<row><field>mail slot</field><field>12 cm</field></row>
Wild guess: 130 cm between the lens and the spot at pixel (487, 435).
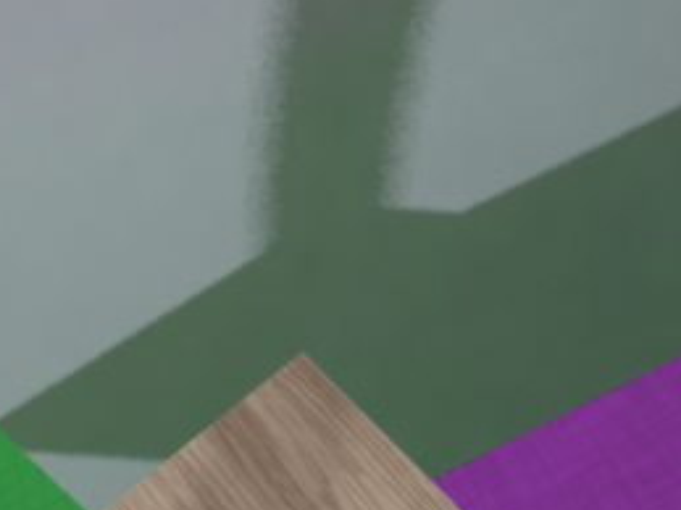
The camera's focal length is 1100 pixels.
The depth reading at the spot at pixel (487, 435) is 107.1 cm.
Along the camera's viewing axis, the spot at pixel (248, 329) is 83.7 cm out.
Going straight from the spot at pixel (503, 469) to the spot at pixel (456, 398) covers 48.7 cm.
